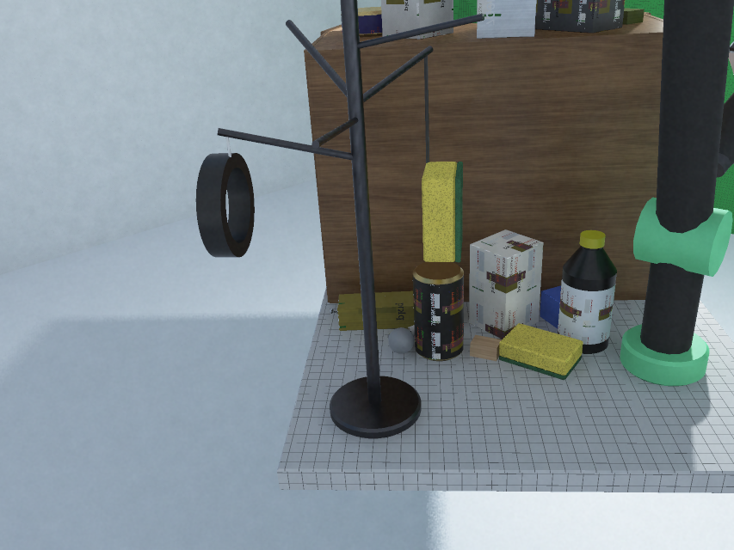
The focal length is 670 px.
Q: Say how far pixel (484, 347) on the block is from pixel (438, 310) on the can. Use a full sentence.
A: Measured in 3D, the distance from pixel (484, 347) on the block to pixel (438, 310) on the can is 3.4in.
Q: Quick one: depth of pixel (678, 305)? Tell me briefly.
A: The distance between the lens and pixel (678, 305) is 31.1in.
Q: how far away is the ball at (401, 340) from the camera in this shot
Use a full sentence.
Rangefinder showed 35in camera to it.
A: The distance between the lens and the ball at (401, 340) is 35in.
